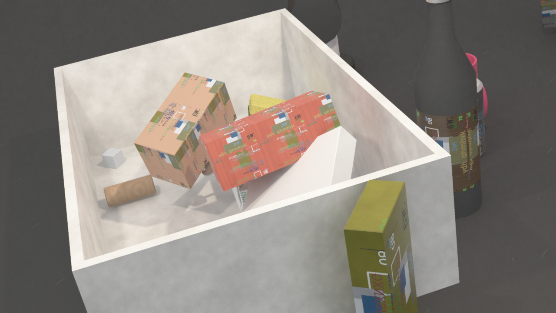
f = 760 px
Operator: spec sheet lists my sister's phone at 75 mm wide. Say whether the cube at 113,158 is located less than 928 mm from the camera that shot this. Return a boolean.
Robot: False
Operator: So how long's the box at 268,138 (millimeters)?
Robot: 164
